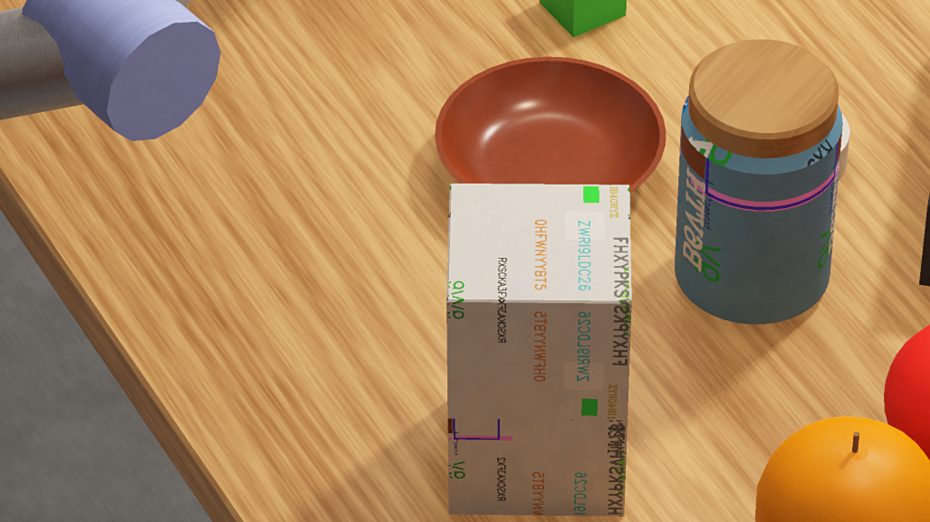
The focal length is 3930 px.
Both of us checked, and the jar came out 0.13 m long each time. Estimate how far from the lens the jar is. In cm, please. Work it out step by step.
Real size ~ 13.0 cm (from the question)
Opposite edges: (751, 324), (766, 38)
Size in the image = sqrt((766 - 751)**2 + (324 - 38)**2) = 286 px
Distance from the camera = focal length * real size / size in the image = 3930 * 13.0 / 286 = 178.6 cm
